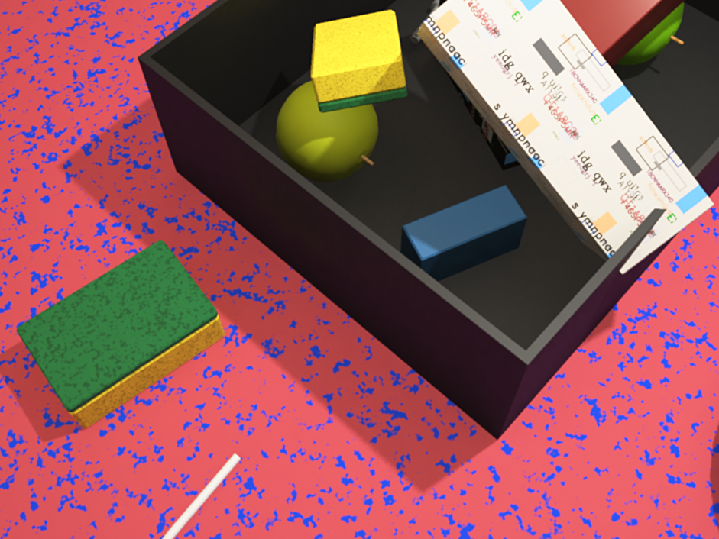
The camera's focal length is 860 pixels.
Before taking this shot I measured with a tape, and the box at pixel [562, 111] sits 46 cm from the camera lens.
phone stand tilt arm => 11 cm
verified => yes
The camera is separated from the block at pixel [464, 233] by 55 cm.
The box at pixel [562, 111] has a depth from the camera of 46 cm.
